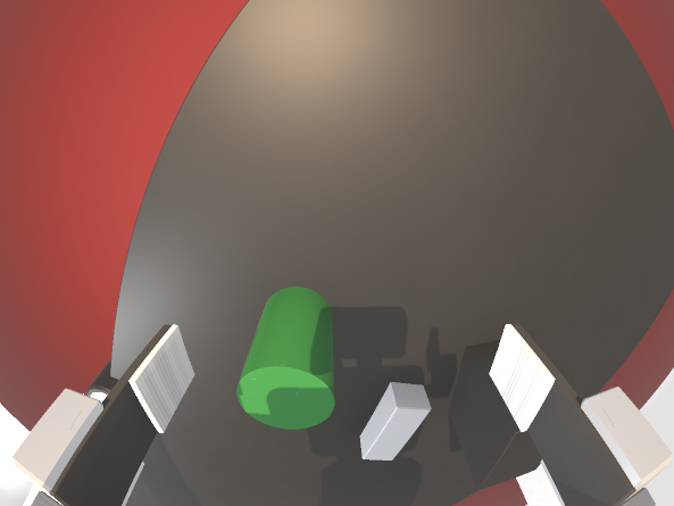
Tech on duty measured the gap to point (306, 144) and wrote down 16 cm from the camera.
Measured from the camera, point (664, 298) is 22 cm away.
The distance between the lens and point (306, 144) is 16 cm.
